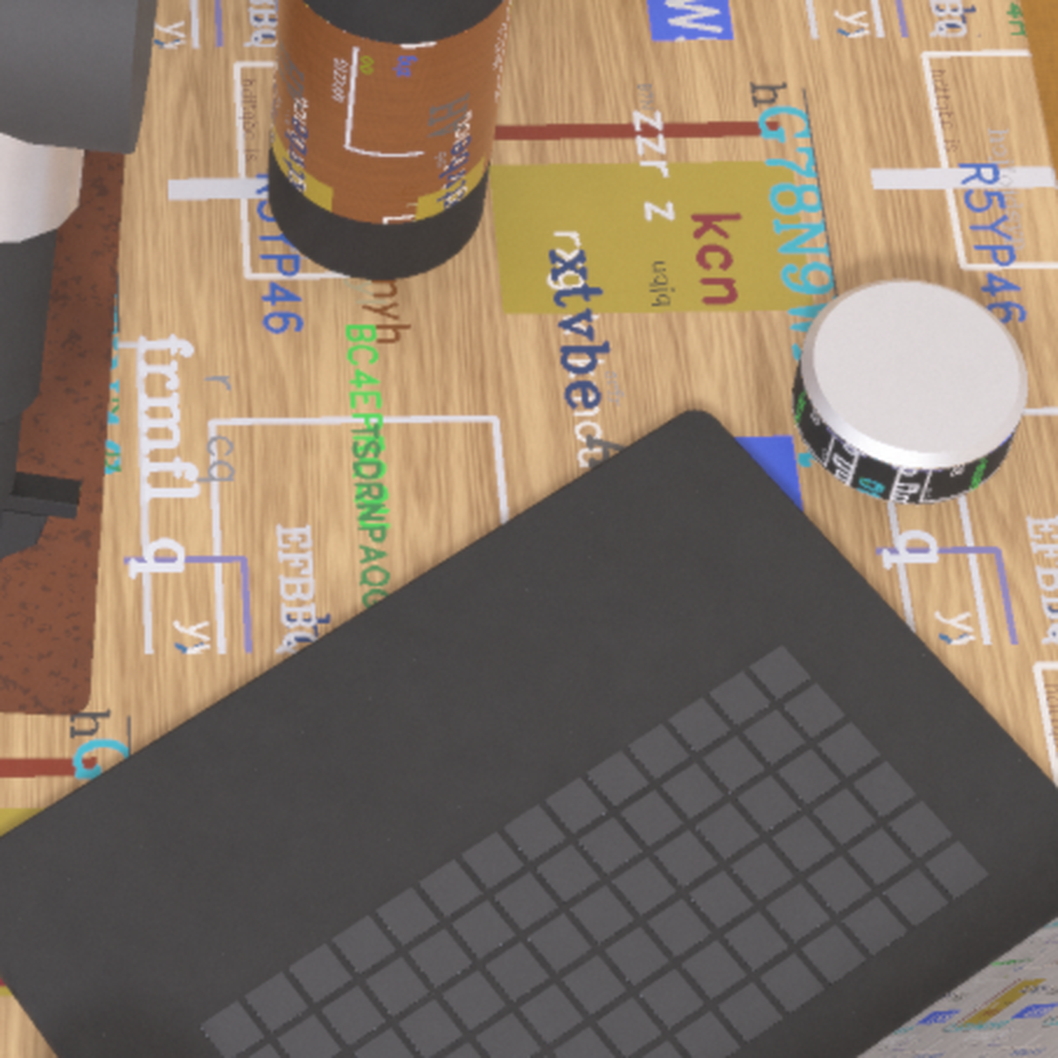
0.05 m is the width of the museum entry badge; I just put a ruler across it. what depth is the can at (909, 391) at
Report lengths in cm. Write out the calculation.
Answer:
Real span: about 8.4 cm
Opposite edges: (797, 364), (1019, 419)
Span in the image = sqrt((1019 - 797)^2 + (419 - 364)^2) = 229 px
Focal length: about 3900 px
Distance from the camera = focal length * real span / span in the image = 3900 * 8.4 / 229 = 143.1 cm
